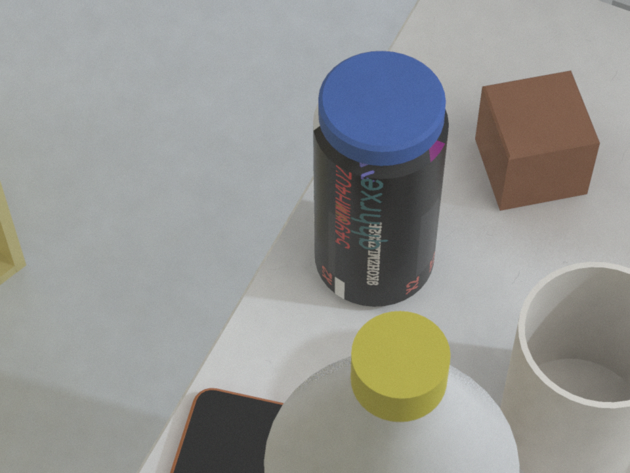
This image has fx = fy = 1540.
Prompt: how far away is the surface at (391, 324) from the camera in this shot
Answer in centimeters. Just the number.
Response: 47

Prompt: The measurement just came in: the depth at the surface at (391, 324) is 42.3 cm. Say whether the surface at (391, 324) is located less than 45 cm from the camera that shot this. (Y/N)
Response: Y

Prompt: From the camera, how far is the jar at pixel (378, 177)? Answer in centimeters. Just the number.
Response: 65.4

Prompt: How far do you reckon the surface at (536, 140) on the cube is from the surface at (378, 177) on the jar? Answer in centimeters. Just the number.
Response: 12.5

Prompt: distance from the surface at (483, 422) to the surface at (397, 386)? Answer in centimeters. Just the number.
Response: 5.6

